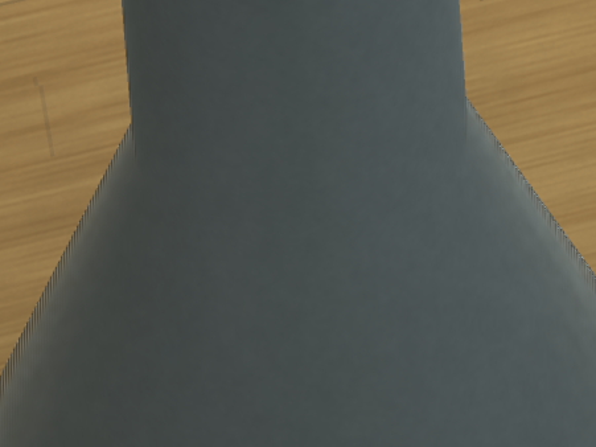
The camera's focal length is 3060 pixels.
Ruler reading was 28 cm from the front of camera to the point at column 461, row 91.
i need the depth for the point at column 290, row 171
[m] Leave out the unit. 0.27
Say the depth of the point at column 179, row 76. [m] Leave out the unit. 0.266
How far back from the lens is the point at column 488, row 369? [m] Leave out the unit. 0.29
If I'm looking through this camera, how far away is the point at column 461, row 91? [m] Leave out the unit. 0.28
